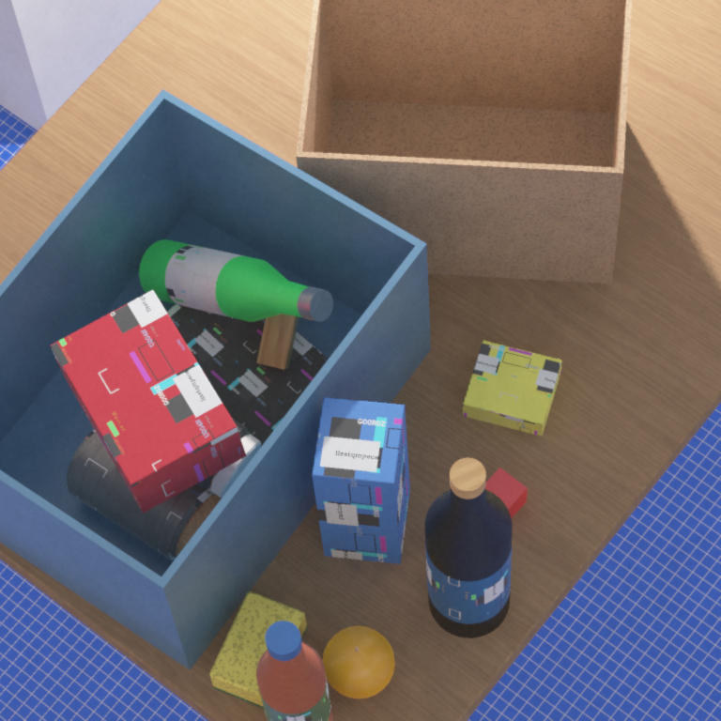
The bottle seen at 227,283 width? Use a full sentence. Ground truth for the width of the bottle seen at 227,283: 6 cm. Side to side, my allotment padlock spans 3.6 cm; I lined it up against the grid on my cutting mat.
Measured across, the bottle seen at 227,283 comes to 6 cm.

